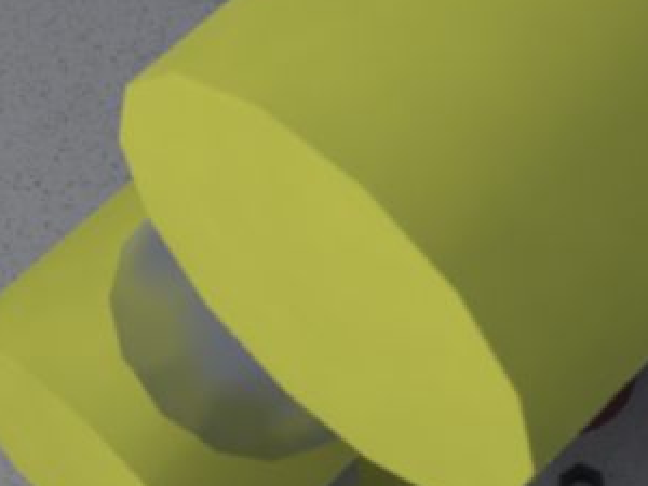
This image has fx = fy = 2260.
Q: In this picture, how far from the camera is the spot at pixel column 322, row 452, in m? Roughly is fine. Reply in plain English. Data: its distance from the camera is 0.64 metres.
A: The range from the camera to the spot at pixel column 322, row 452 is 0.64 metres.
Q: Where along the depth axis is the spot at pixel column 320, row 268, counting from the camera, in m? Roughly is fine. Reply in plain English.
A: The camera is separated from the spot at pixel column 320, row 268 by 0.41 metres.
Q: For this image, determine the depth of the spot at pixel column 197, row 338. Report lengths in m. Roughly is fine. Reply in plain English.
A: The z-distance from the camera to the spot at pixel column 197, row 338 is 0.55 metres.
